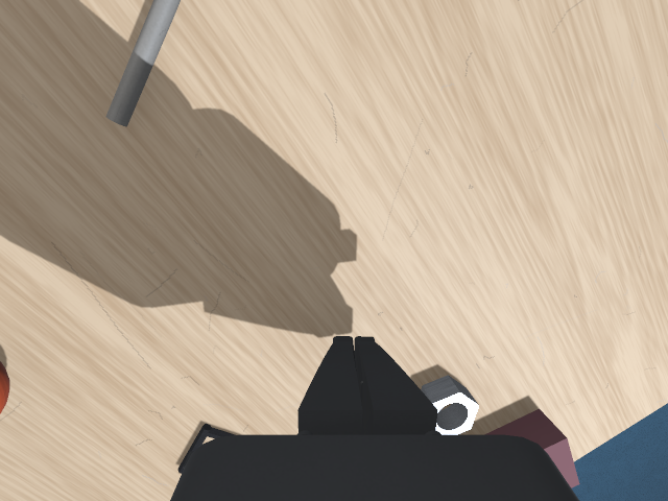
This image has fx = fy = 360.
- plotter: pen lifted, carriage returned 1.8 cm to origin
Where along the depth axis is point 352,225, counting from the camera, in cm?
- Roughly 15.4cm.
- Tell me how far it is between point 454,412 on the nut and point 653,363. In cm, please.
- Roughly 12.5cm.
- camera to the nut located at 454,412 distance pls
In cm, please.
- Roughly 18.9cm.
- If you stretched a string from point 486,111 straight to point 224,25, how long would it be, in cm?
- Roughly 10.6cm.
